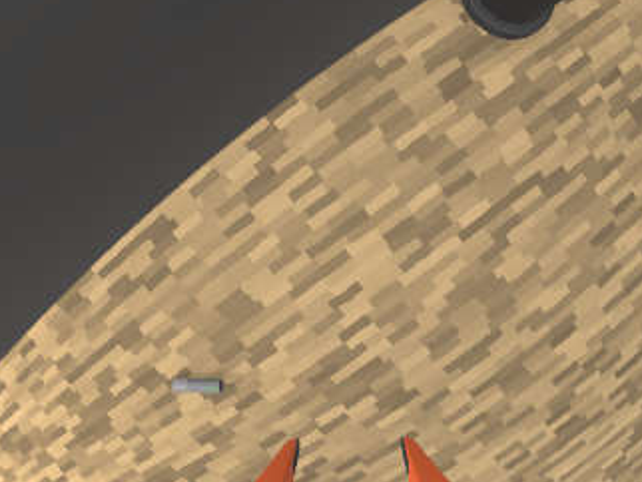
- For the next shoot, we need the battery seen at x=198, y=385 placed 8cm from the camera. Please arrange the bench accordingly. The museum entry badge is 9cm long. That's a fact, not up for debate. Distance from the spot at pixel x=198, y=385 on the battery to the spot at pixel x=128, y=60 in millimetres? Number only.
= 326
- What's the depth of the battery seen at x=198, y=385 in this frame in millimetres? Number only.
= 415
